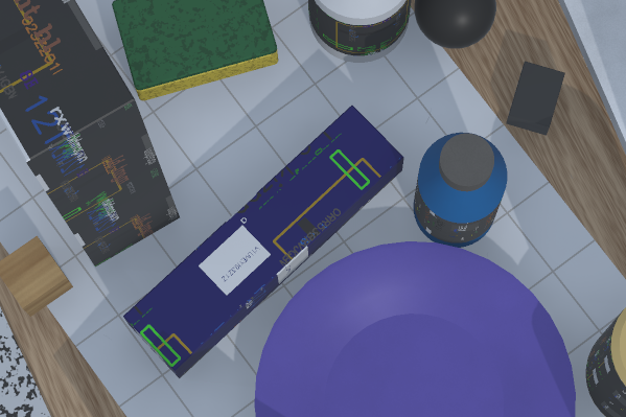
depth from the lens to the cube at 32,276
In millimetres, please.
about 1170 millimetres
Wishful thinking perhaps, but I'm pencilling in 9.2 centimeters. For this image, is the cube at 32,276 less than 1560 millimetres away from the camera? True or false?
true
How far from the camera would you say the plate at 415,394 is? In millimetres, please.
about 1180 millimetres
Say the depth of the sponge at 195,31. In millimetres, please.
about 1201 millimetres
